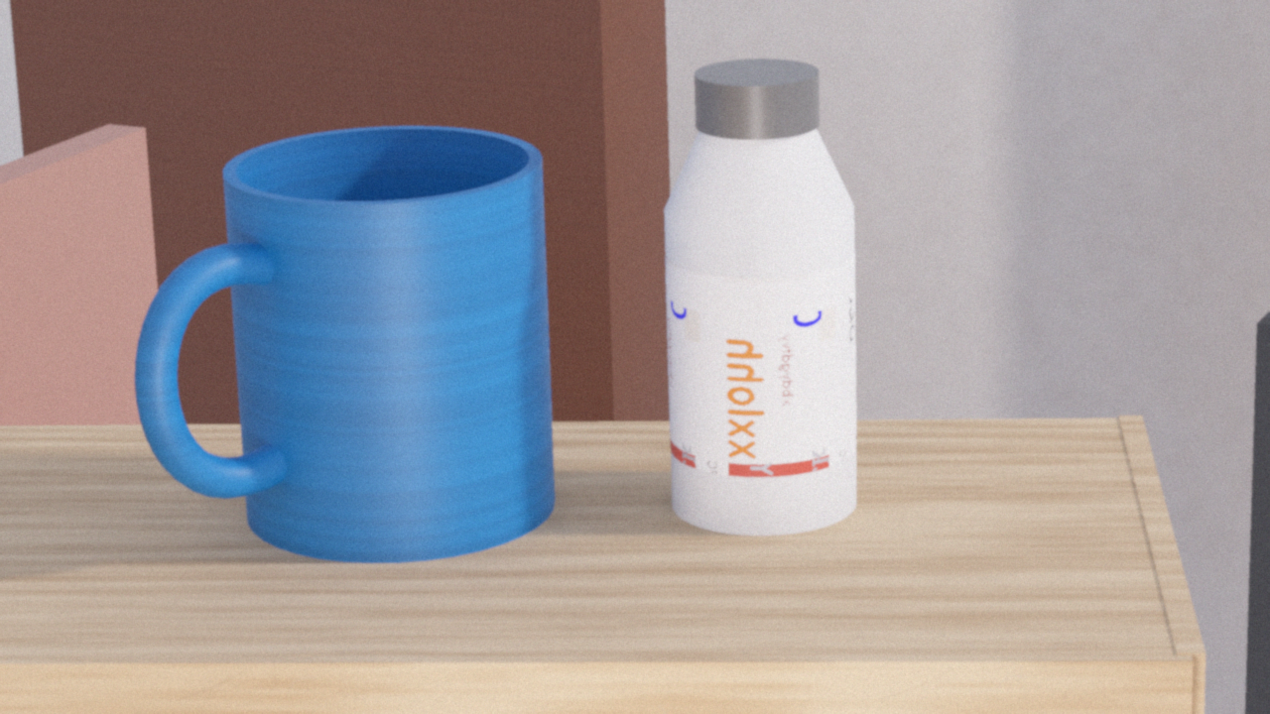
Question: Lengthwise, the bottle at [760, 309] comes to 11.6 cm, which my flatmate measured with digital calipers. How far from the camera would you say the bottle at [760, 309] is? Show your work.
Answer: True size ≈ 11.6 cm (your figure)
Opposite edges: (758, 58), (762, 534)
Apparent size = √((762 − 758)² + (534 − 58)²) = 476 px
Focal length ≈ 3260 px
Distance from the camera = focal length × true size / apparent size = 3260 × 11.6 / 476 = 79.4 cm
